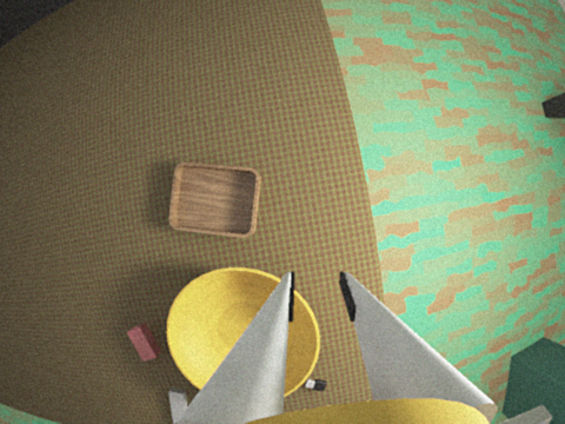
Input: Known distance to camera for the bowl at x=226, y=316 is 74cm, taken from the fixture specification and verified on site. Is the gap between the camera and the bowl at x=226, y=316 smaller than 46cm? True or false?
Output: False.
